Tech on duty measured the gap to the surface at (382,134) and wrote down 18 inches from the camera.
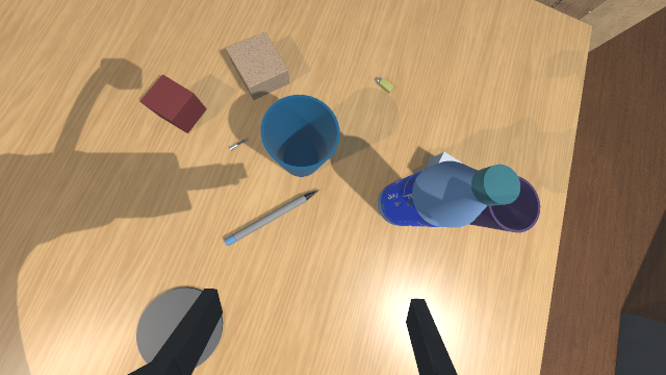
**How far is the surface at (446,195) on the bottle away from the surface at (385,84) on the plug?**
roughly 11.6 inches

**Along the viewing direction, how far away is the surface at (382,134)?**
18 inches

